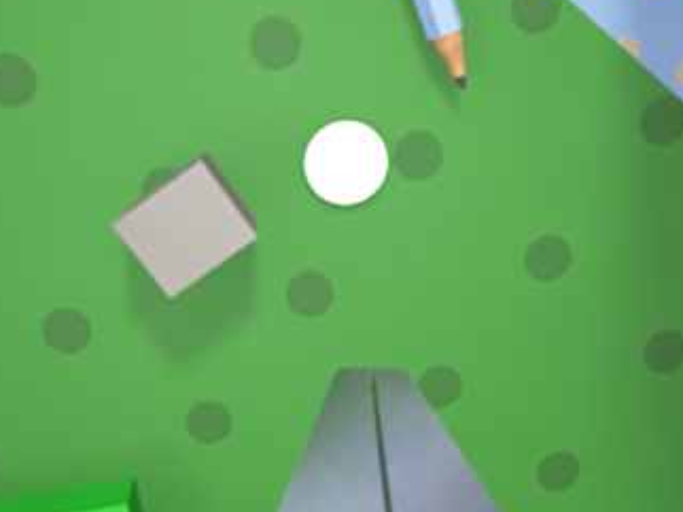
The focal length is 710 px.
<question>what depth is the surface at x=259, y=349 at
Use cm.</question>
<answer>19.1</answer>
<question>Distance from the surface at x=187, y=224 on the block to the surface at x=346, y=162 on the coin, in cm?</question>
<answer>4.4</answer>
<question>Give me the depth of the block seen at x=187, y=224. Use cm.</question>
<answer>16</answer>
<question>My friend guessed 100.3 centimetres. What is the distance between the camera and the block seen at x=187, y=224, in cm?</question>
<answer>16</answer>
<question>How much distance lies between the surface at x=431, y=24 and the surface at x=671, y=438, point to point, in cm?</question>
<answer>13.9</answer>
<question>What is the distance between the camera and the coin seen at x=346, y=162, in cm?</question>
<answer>17.9</answer>
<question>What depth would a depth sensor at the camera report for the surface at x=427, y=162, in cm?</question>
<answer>18.4</answer>
